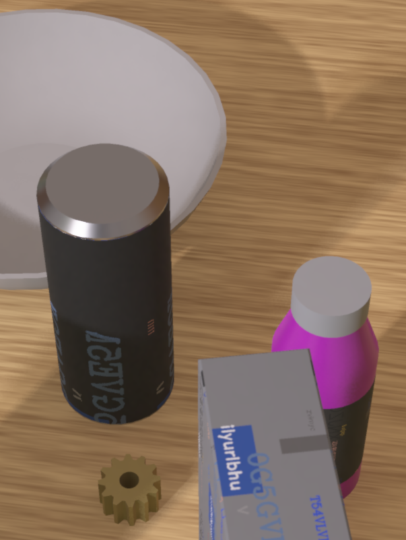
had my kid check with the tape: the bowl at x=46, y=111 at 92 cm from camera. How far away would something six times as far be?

Going by the figure you gave, it's 552 cm.

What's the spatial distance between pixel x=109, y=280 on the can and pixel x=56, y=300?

As the crow flies, pixel x=109, y=280 on the can to pixel x=56, y=300 is 4 cm.

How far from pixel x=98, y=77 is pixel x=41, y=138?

Going straight from pixel x=41, y=138 to pixel x=98, y=77 covers 6 cm.

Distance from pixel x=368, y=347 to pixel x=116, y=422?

As the crow flies, pixel x=116, y=422 to pixel x=368, y=347 is 17 cm.

